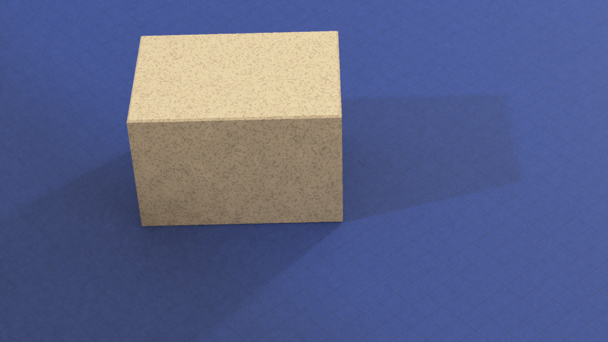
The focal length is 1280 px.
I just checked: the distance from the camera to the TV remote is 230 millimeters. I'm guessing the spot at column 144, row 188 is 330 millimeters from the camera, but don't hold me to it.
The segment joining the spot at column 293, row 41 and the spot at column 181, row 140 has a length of 69 millimeters.
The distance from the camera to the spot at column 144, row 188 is 522 millimeters.
